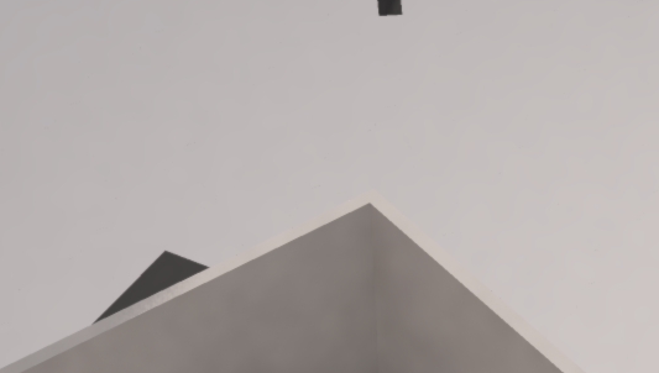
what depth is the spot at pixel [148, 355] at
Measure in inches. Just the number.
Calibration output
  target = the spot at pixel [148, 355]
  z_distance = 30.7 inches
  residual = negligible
30.7
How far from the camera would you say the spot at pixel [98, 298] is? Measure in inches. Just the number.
82.1
